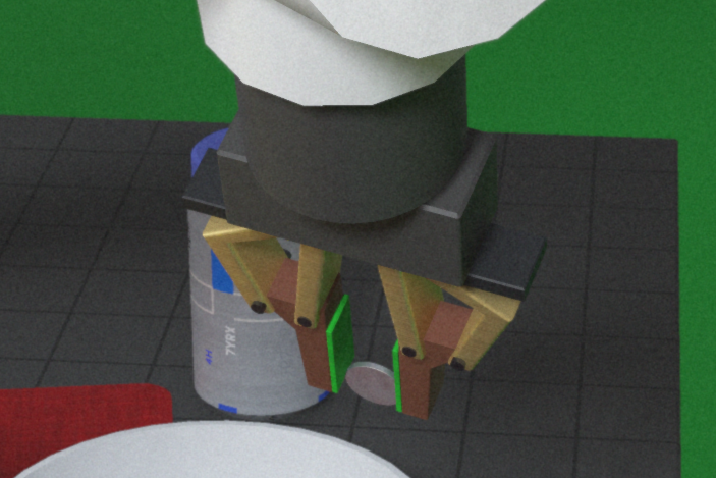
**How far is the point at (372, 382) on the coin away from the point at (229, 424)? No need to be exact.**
8 inches

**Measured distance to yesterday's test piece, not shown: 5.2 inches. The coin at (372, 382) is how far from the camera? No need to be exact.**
31 inches

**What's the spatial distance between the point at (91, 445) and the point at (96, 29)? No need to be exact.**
129 inches

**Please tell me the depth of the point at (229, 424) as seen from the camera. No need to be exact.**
39 inches

